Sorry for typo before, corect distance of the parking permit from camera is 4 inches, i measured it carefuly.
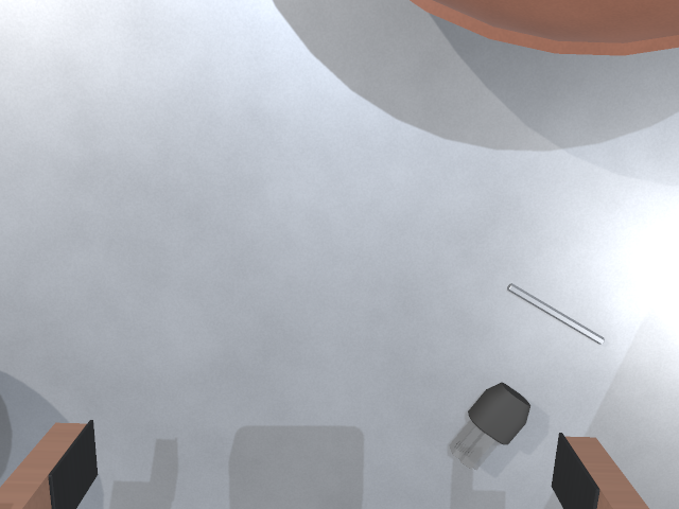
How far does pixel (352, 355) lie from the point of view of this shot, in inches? Approx. 8.9 inches.
